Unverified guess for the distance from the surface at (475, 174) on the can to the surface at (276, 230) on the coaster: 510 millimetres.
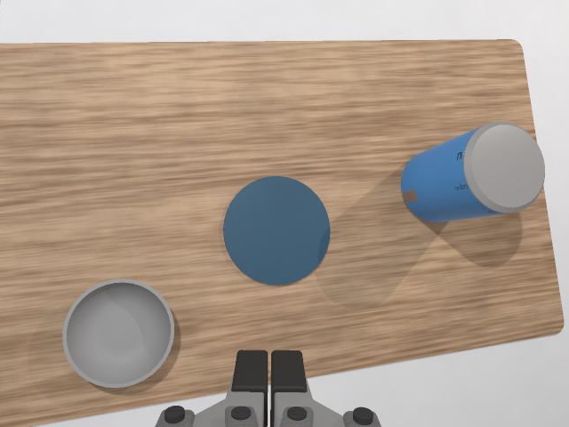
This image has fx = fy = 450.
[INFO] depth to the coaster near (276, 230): 415 millimetres
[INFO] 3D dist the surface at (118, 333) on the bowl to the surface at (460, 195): 307 millimetres
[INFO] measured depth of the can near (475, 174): 346 millimetres
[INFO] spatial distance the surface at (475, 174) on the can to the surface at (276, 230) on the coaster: 175 millimetres
